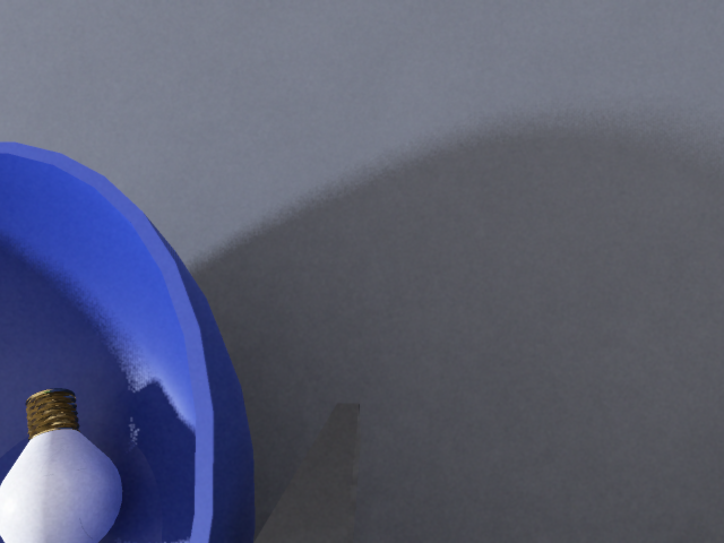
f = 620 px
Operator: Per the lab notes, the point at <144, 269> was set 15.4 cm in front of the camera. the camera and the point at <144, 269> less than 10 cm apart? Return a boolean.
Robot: False
